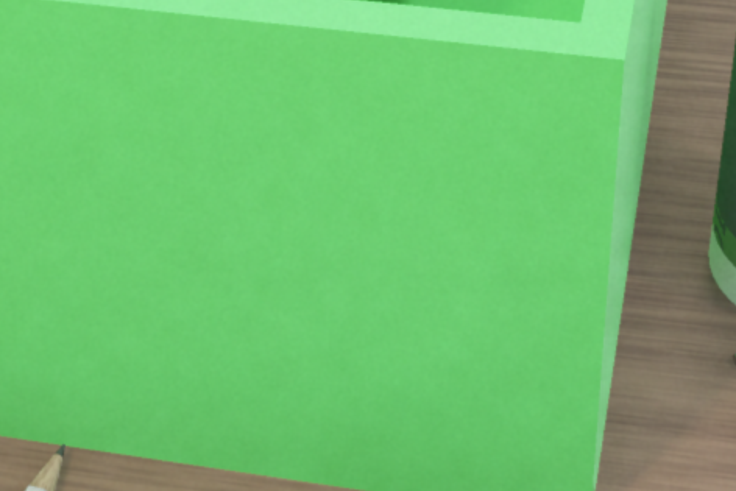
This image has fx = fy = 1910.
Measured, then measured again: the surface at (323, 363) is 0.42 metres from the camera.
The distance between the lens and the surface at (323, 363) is 0.42 metres.
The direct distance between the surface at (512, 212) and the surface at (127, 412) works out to 0.122 metres.
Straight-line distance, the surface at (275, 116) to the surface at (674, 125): 0.195 metres.
